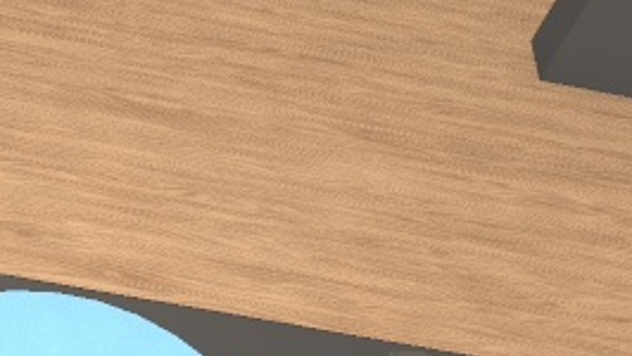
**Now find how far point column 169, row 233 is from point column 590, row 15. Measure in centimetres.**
71.6 centimetres

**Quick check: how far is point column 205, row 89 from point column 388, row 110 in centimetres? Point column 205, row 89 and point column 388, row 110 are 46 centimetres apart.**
46 centimetres

